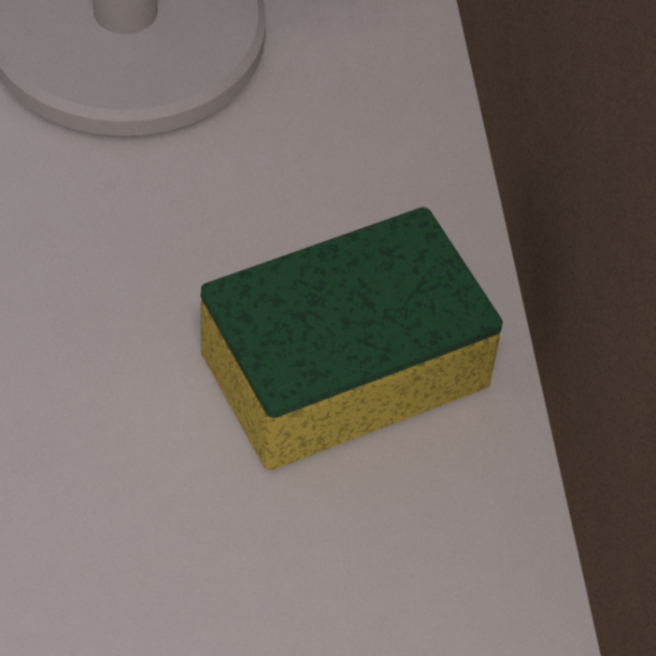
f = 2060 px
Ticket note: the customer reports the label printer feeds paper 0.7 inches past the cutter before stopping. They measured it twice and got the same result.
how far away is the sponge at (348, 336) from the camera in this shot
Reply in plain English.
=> The camera depth at the sponge at (348, 336) is 26.5 inches.
